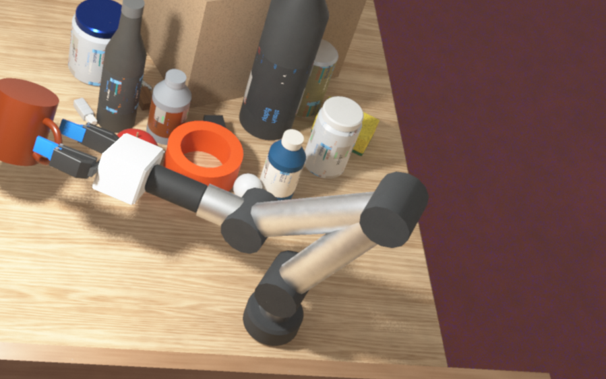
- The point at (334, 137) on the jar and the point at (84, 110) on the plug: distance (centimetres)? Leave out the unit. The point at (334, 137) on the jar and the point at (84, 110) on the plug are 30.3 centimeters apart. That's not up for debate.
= 30.3
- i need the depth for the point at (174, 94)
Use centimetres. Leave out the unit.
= 119.6
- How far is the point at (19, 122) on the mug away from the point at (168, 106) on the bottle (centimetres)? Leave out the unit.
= 20.9
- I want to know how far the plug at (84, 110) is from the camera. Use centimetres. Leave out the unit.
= 123.5
